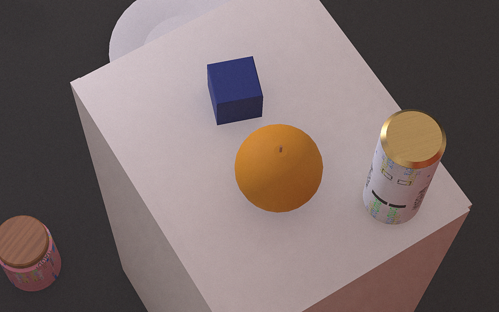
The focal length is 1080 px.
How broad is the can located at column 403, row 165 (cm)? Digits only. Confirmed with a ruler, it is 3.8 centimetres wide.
3.8
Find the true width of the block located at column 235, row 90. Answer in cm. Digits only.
3.4
